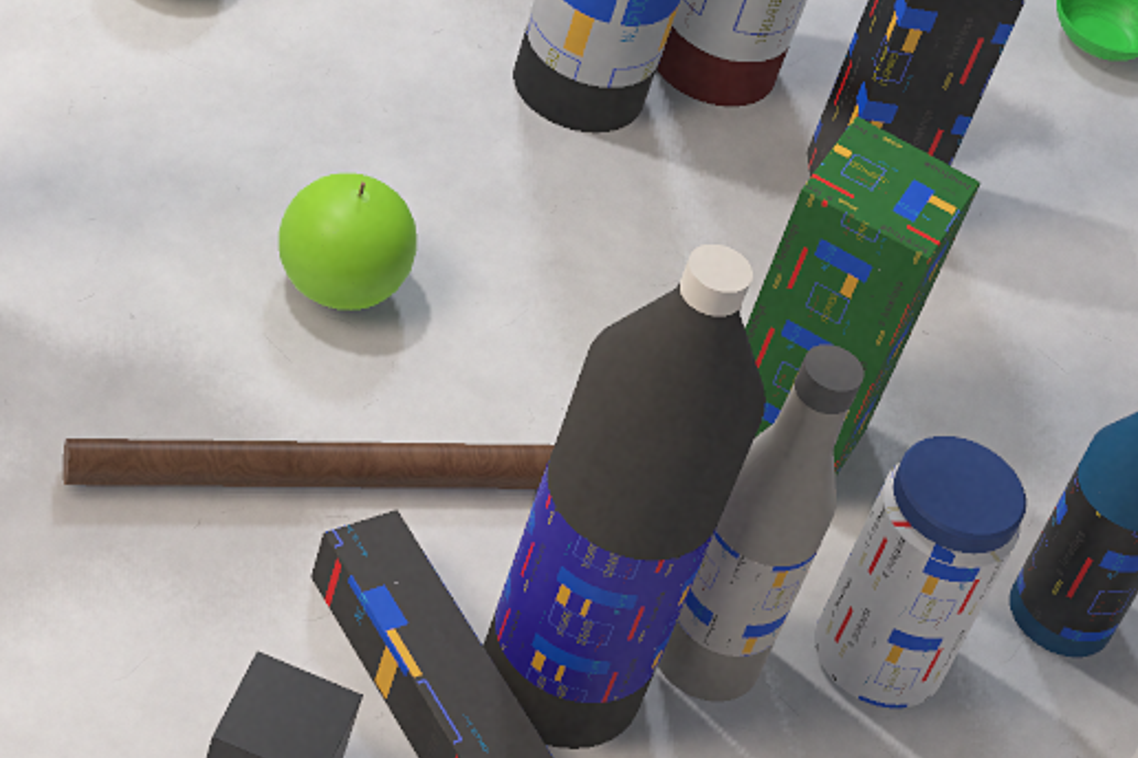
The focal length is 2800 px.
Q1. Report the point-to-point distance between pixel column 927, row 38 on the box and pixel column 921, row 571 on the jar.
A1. 0.37m

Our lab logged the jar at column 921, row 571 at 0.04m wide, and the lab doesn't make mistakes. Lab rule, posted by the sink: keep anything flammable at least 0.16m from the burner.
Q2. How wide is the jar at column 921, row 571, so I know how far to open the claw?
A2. 0.04m

